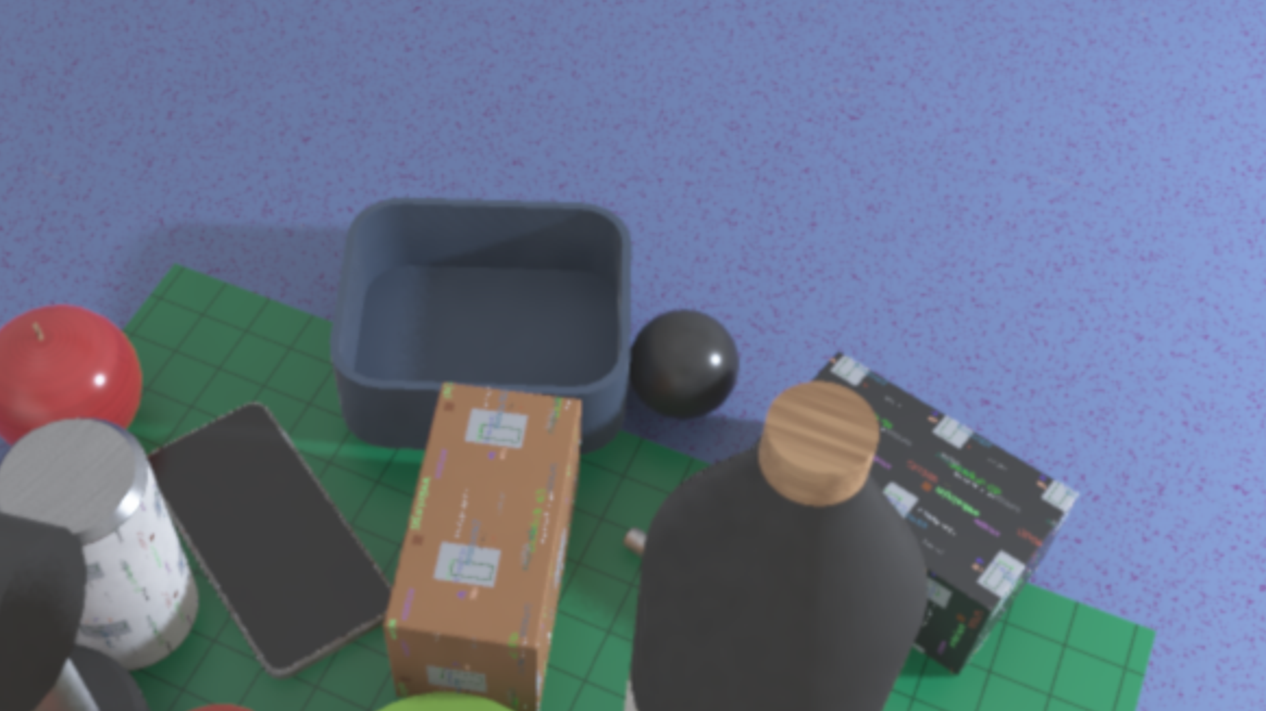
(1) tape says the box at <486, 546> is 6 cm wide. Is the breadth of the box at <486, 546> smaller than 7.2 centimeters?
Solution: yes
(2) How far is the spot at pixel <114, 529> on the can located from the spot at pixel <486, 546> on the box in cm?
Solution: 13.8 centimeters
